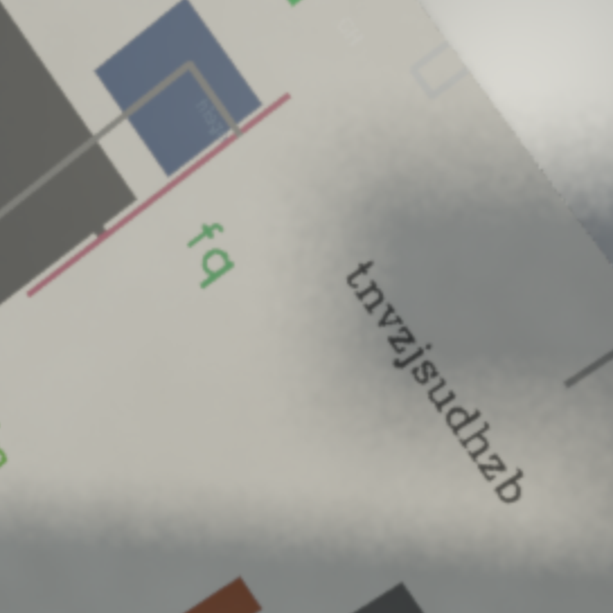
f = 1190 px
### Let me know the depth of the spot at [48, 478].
I'd say 5.6 inches.

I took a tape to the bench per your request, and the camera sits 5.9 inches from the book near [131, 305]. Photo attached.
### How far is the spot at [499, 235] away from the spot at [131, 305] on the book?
1.8 inches

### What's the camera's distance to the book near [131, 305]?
It's 5.9 inches, as stated.

